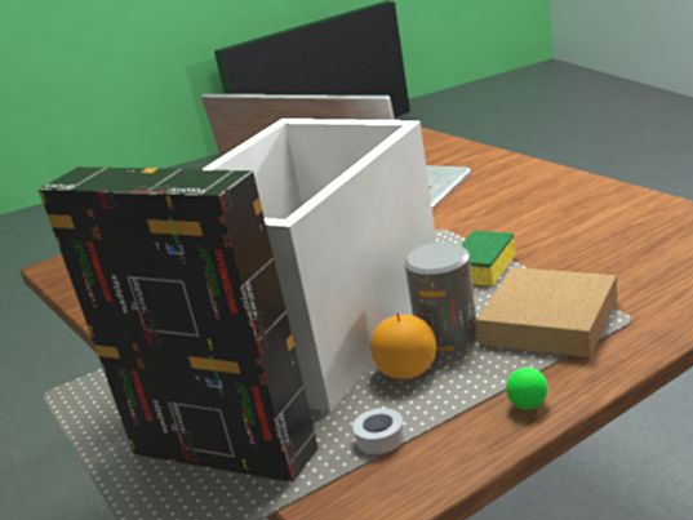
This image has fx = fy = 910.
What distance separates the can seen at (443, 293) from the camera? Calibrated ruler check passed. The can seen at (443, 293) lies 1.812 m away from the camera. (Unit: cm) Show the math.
Depth = 181.2 cm (from the question)
So the depth is 181.2 cm.
